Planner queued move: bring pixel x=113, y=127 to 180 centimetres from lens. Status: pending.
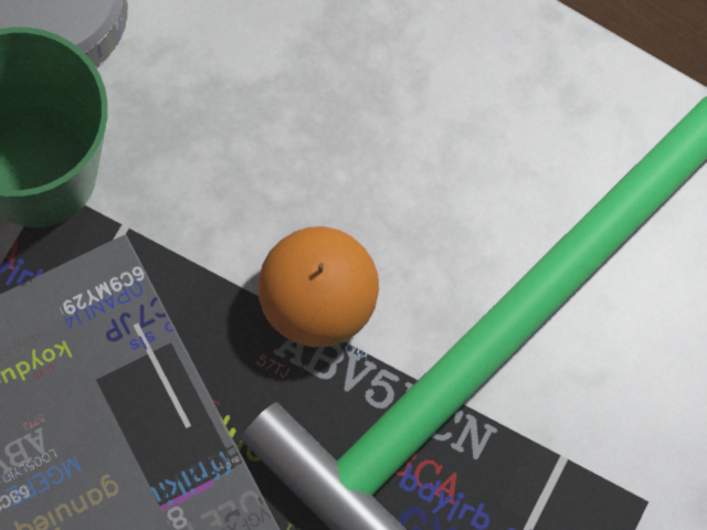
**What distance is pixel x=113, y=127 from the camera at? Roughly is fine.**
Approx. 98 centimetres

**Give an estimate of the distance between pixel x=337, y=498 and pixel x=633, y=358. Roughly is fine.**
Approx. 18 centimetres

